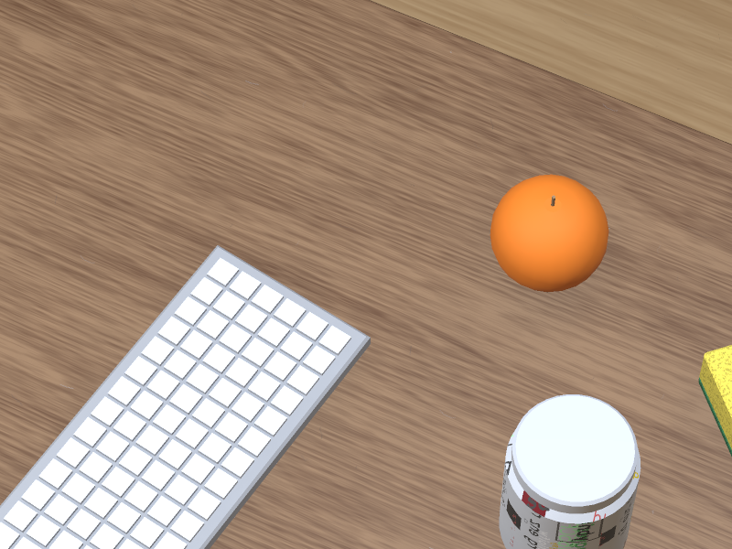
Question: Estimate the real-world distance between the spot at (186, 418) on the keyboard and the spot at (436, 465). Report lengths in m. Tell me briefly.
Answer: The distance is about 0.17 meters.

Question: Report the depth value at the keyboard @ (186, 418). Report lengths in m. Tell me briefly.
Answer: It's about 1.93 meters away.

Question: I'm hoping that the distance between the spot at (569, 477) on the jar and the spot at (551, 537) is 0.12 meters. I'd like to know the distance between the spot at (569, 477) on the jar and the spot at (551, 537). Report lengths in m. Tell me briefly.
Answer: About 0.05 meters apart.

